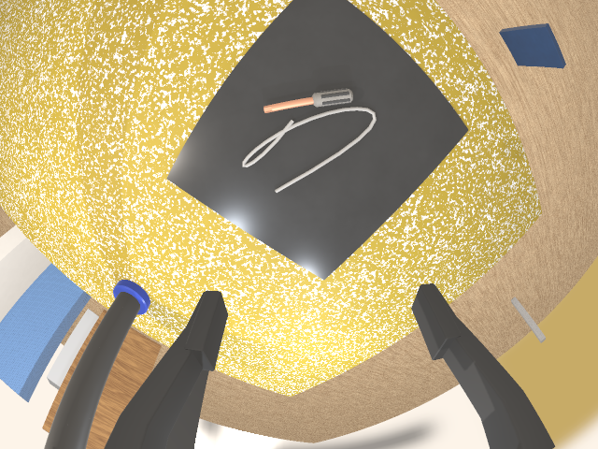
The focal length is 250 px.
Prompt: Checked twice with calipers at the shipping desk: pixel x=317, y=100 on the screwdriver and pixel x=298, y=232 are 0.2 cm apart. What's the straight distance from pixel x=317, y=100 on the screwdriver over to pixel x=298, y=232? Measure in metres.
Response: About 0.196 meters, going by the photo. Is 0.2 cm a typo?

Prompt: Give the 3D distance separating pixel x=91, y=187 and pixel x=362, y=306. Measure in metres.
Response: About 0.568 meters

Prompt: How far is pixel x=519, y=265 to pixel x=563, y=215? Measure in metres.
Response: About 0.75 meters

